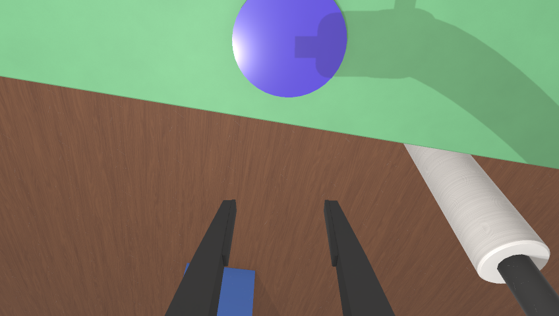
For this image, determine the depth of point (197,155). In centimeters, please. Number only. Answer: 135.4
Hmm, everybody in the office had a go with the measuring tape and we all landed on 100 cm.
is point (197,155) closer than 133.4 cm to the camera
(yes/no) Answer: yes
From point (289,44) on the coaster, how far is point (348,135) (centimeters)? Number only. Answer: 77.7
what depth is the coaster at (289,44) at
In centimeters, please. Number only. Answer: 21
